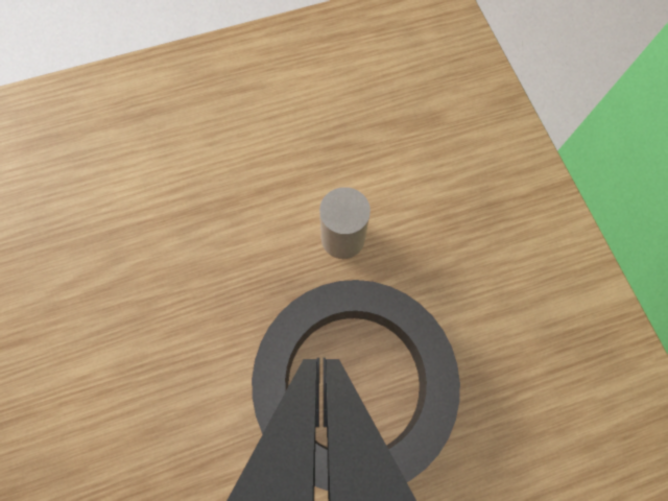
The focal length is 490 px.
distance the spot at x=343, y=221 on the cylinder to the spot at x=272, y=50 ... 0.17 m.
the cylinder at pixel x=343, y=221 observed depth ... 0.27 m.
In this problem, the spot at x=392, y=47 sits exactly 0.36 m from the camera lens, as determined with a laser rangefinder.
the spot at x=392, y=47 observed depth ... 0.36 m.
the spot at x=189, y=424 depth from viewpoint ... 0.28 m.
